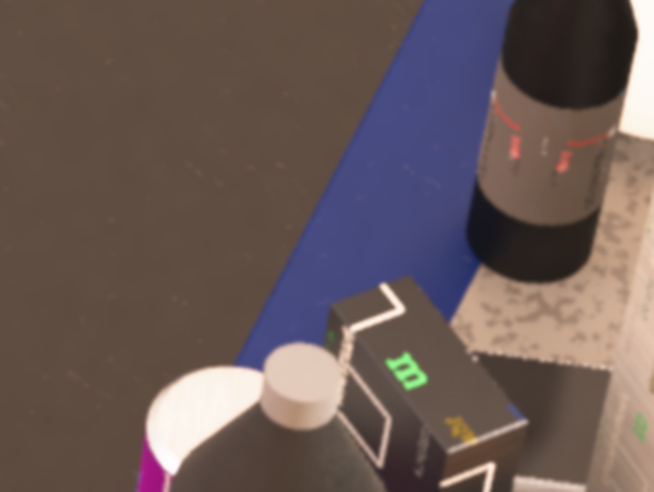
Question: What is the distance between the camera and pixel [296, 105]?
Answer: 12.8ft

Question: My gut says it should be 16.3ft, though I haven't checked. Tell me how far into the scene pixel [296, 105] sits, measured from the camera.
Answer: 12.8ft

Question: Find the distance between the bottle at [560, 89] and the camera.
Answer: 9.1ft

